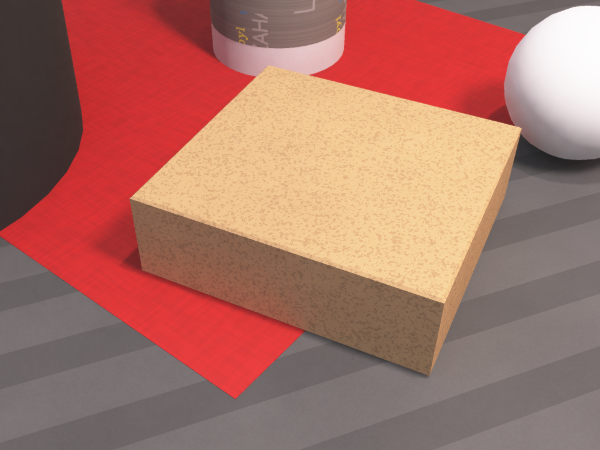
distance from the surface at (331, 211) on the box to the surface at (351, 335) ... 3.6 centimetres.
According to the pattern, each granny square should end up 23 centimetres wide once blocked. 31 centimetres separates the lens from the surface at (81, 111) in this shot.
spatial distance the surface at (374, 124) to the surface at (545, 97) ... 6.4 centimetres.
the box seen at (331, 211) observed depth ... 21.7 centimetres.
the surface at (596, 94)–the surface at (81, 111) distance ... 20.3 centimetres.
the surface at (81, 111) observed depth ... 31 centimetres.
